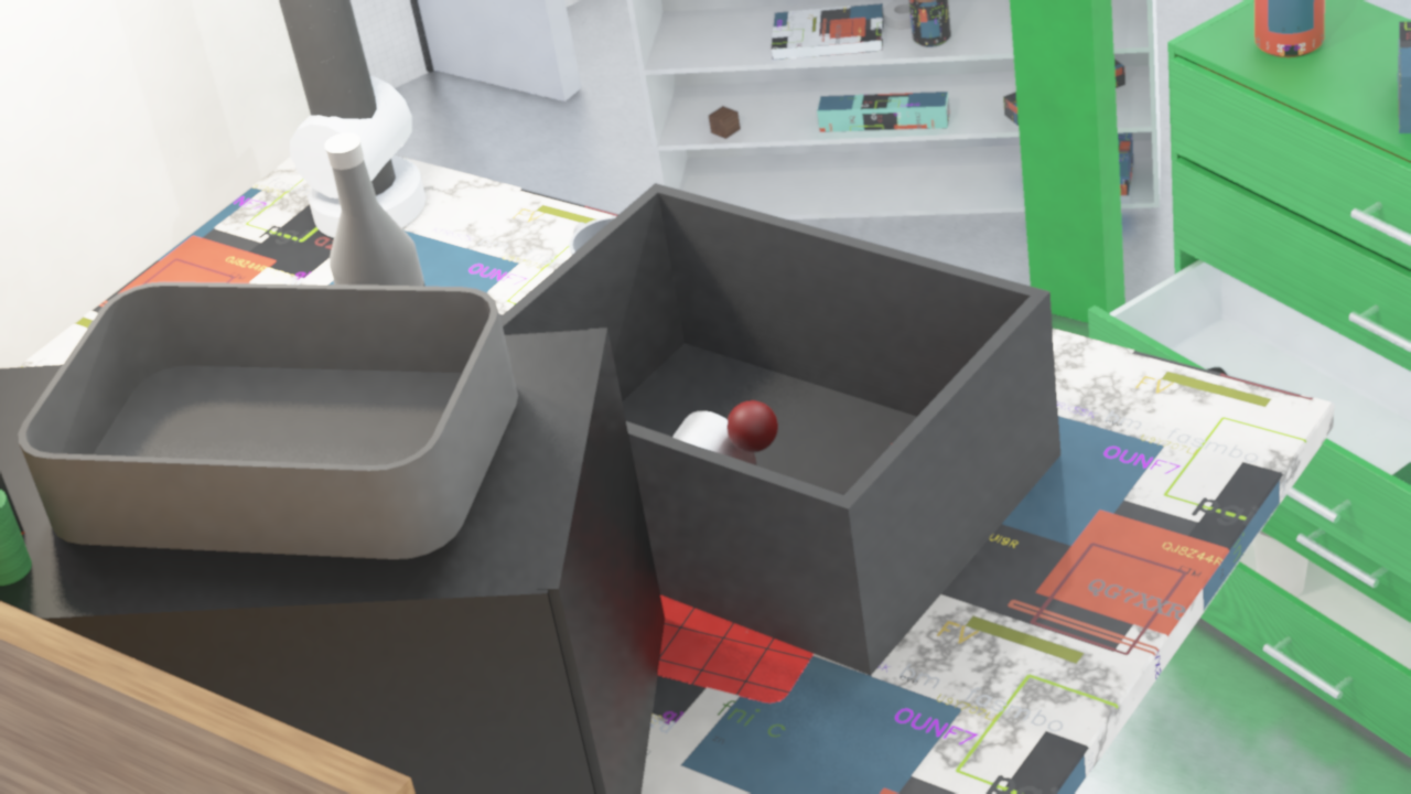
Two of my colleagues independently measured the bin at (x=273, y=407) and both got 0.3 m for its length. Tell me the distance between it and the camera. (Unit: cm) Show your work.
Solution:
Real span = 30.0 cm (given)
Edges: (28, 415), (506, 424)
Span in pixels = √((506 − 28)² + (424 − 415)²) = 478 px
Focal length ≈ 2520 px
Distance from the camera = focal length × real span / span in pixels = 2520 × 30.0 / 478 = 158.2 cm
